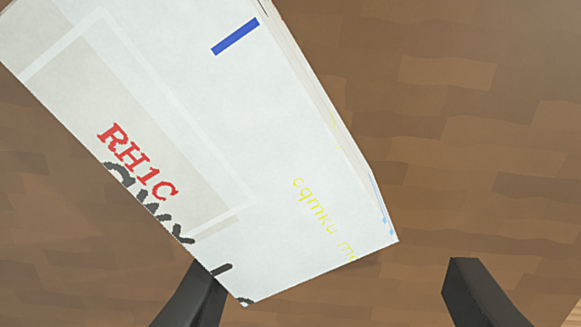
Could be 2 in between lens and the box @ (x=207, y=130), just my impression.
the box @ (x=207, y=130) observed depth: 3 in
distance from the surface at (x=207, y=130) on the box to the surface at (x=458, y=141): 3.6 in
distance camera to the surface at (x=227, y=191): 3.3 in
